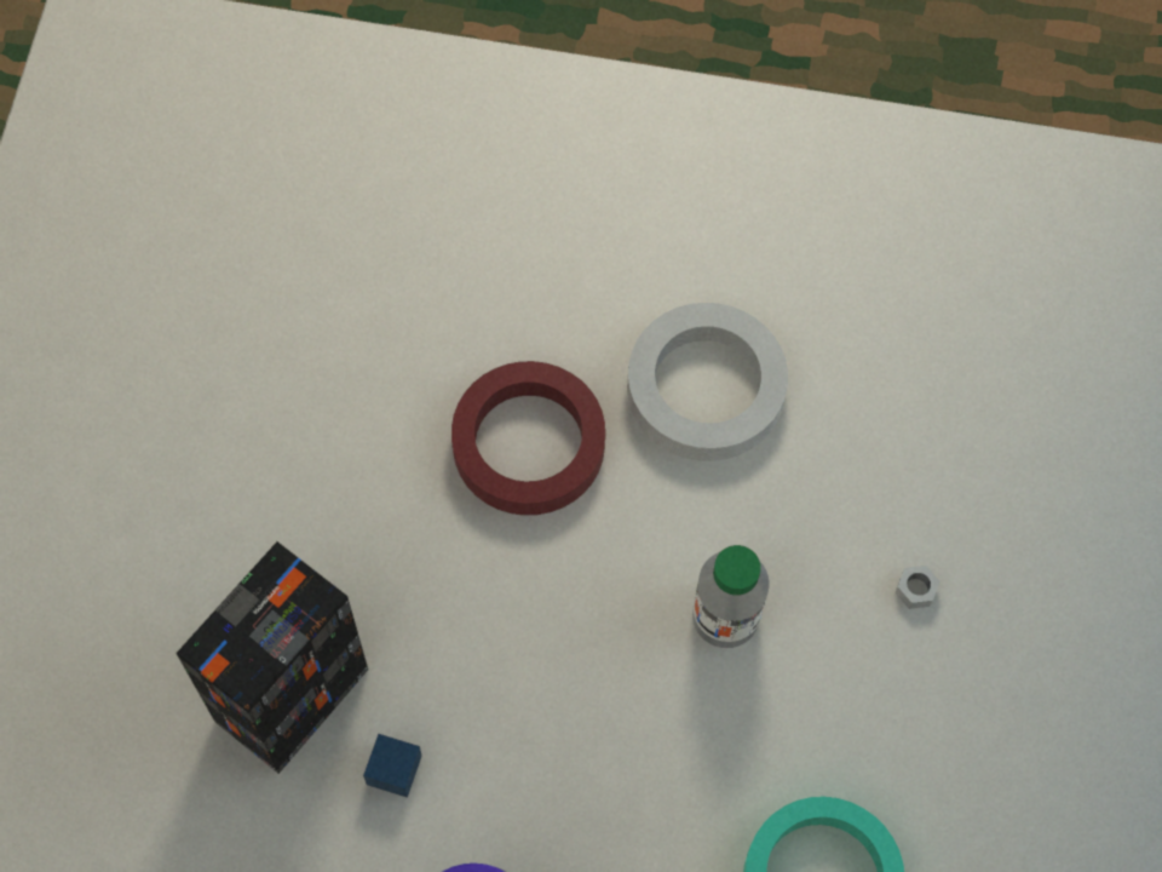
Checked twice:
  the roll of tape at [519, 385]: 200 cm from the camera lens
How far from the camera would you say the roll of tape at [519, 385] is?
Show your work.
Distance from the camera = 200.0 cm (given)
There's nothing to calculate: the depth is 200.0 cm.
